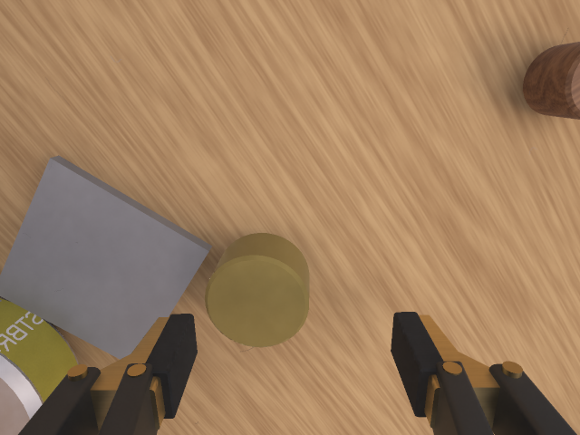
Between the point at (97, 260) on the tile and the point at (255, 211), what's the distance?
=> 73 millimeters
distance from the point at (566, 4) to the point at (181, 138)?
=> 148 millimeters
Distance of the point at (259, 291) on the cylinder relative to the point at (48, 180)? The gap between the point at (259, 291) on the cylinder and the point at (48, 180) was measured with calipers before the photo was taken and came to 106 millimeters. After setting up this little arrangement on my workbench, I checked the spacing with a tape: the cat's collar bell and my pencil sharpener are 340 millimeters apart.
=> 106 millimeters
